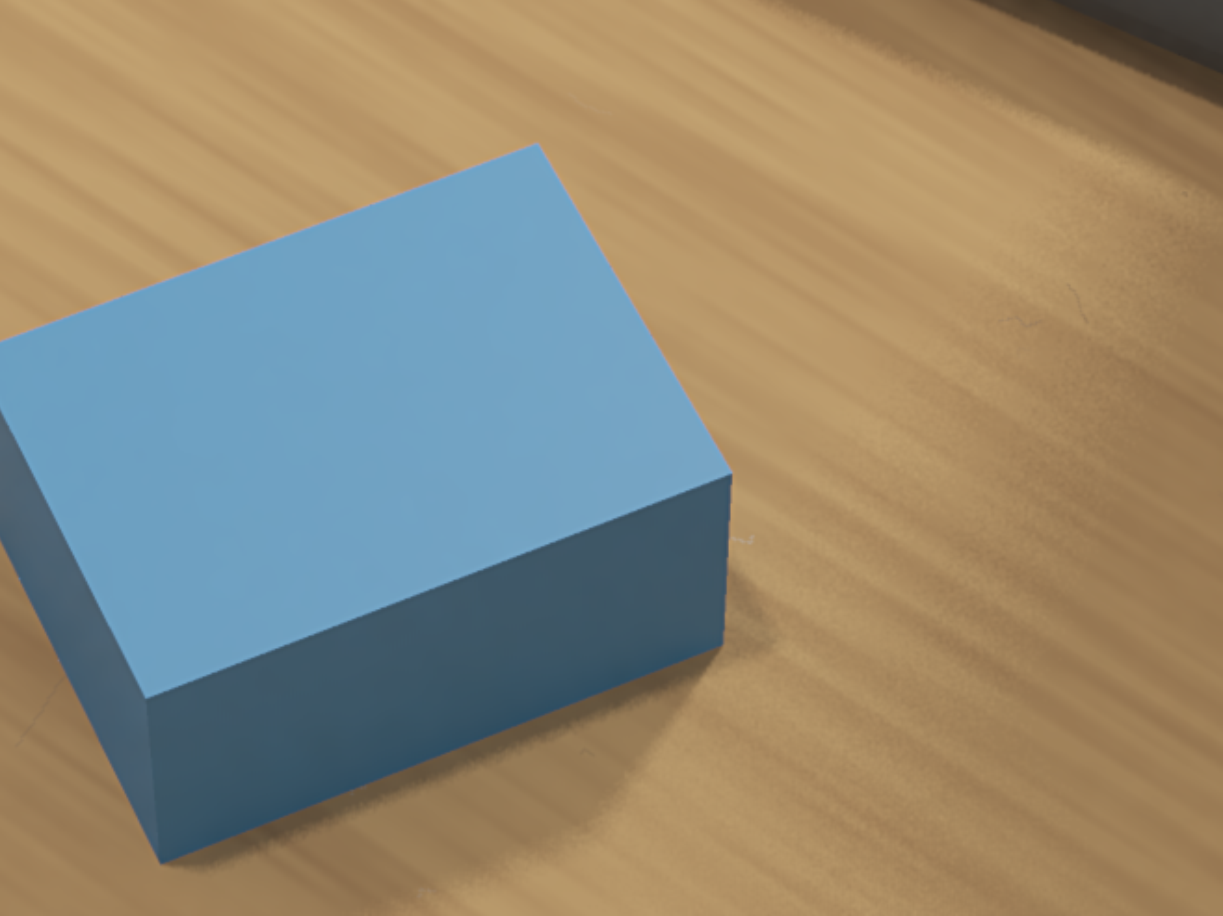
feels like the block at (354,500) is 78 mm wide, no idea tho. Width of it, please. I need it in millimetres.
79 mm
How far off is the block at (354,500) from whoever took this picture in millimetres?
687 mm
